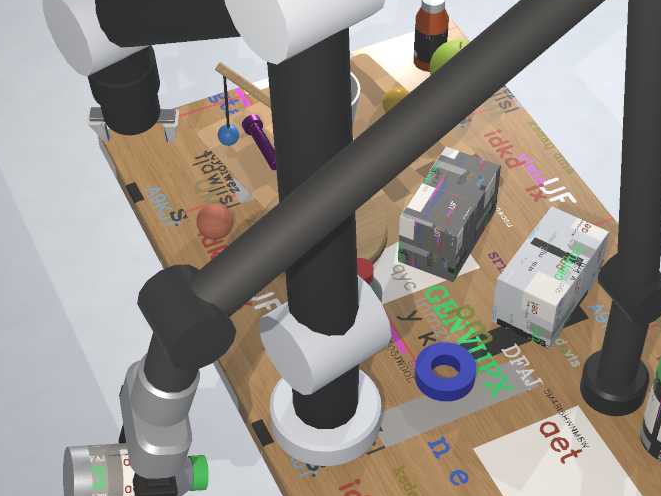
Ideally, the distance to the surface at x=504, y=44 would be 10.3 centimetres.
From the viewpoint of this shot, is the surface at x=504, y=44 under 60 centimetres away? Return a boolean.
false

